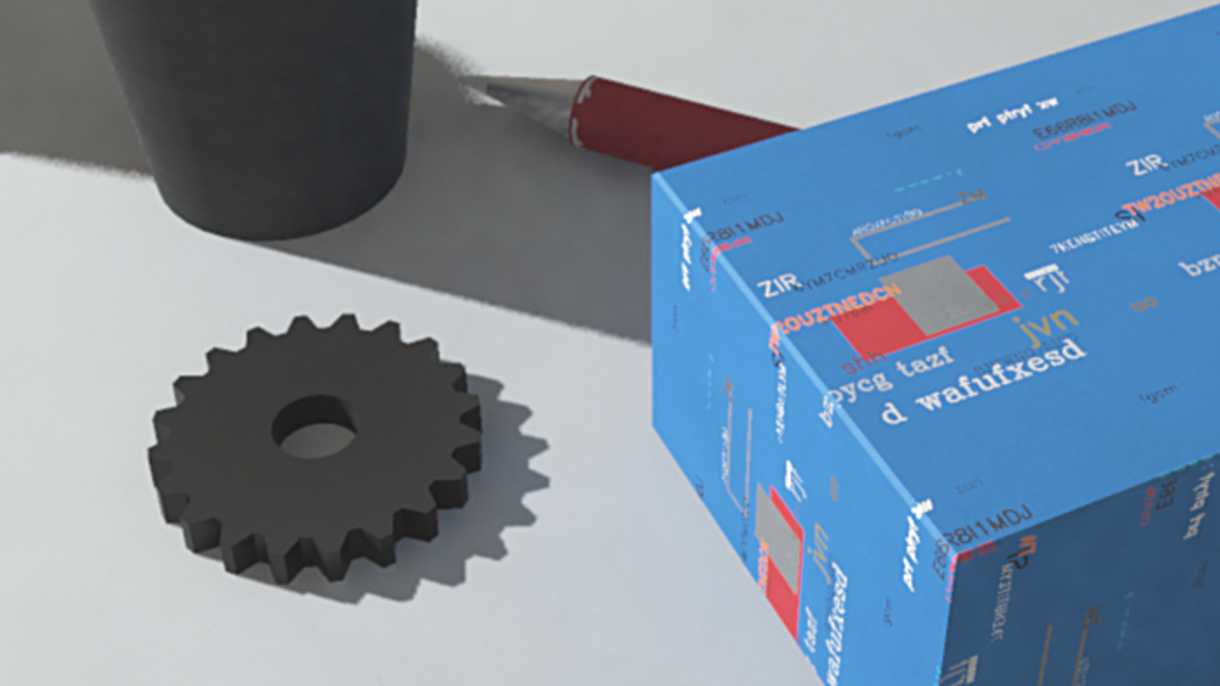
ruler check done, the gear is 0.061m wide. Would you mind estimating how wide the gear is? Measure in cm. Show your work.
Physical size = 6.1 cm (as stated)
So the width is 6.1 cm.
